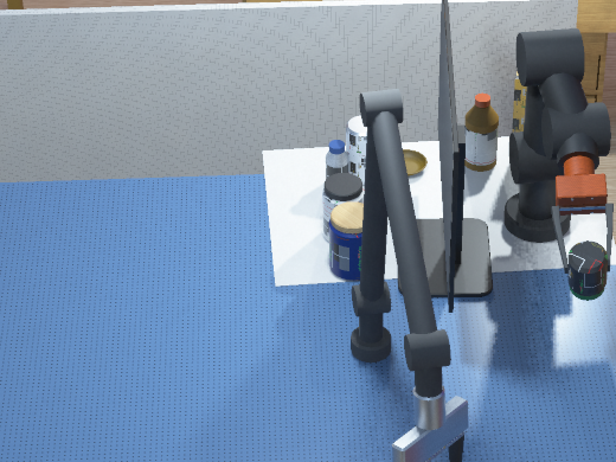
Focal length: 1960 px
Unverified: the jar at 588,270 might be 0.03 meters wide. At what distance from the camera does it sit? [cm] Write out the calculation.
Actual span ~ 6.4 cm
Edges: (568, 270), (607, 270)
Span in the image = 607 - 568 = 39 px
Distance = focal length * actual span / span in the image = 1960 * 6.4 / 39 = 321.6 cm
